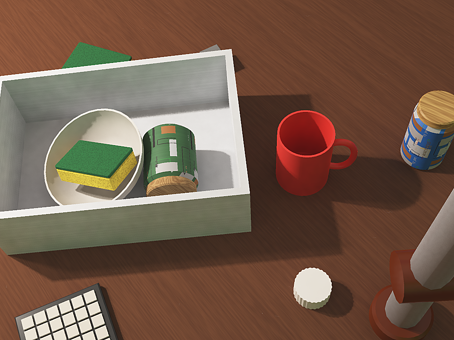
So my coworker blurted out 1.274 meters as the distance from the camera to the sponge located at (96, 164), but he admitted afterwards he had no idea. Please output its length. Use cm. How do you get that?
Depth ≈ 94.2 cm
Opposite edges: (60, 160), (131, 170)
Size in the image = √((131 - 60)² + (170 - 160)²) = 72 px
Focal length ≈ 610 px
Actual size = depth · size in the image / focal length = 94.2 · 72 / 610 = 11.1 cm
